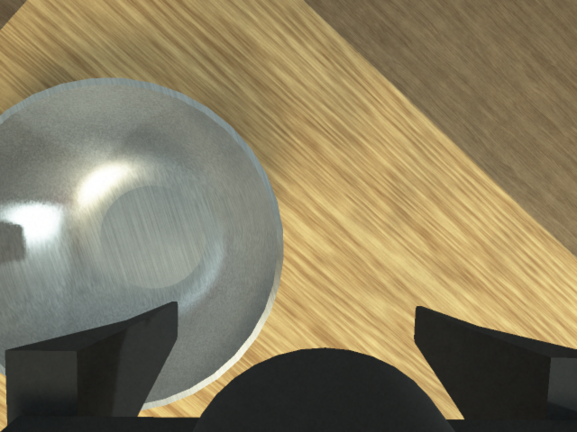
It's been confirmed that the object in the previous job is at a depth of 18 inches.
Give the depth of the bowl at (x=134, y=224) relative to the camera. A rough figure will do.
The depth is 8 inches.
